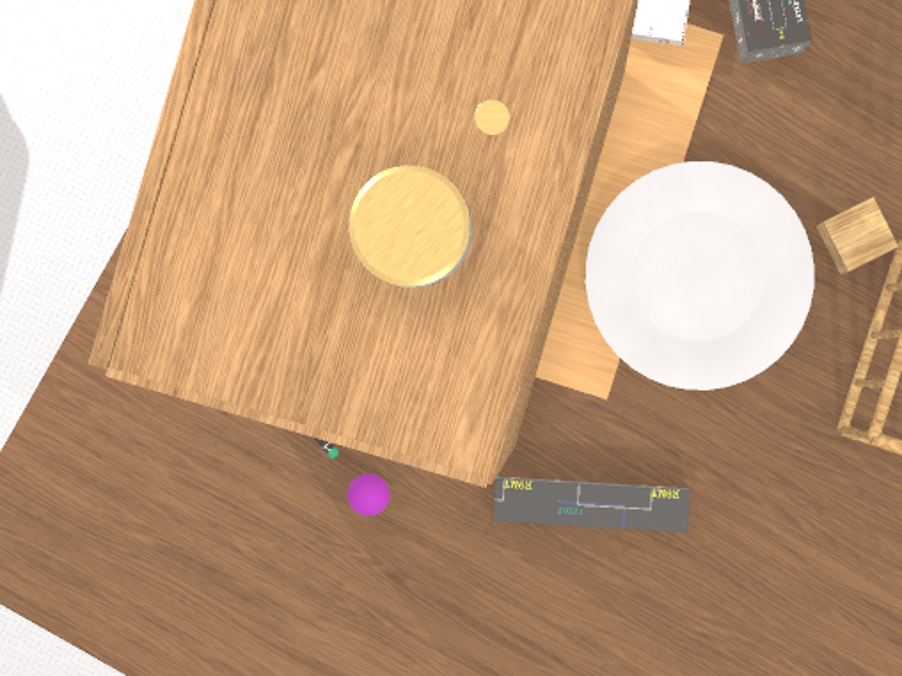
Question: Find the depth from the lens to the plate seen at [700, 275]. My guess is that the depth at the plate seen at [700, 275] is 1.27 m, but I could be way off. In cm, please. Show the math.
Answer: True size: about 23.1 cm
Opposite edges: (586, 275), (814, 275)
Size in pixels = 814 - 586 = 228 px
Focal length: about 1810 px
Distance from the camera = focal length * true size / size in pixels = 1810 * 23.1 / 228 = 183.4 cm
